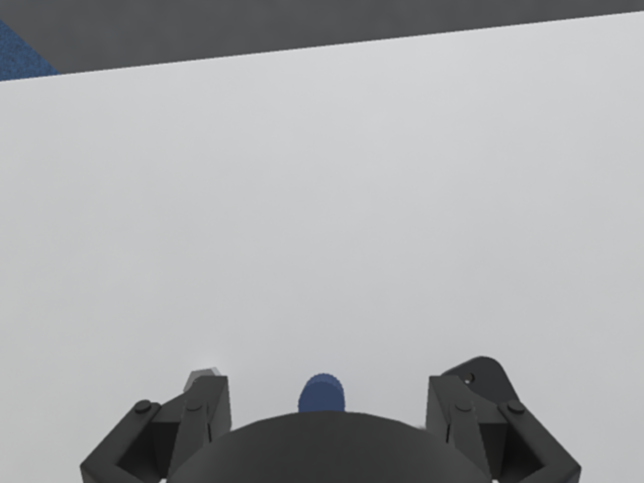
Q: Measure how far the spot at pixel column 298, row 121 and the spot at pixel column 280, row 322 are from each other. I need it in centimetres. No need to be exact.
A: 9 cm
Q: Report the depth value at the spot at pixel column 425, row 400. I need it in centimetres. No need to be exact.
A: 15 cm
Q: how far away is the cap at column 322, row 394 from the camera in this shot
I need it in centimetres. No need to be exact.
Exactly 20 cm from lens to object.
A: 20 cm
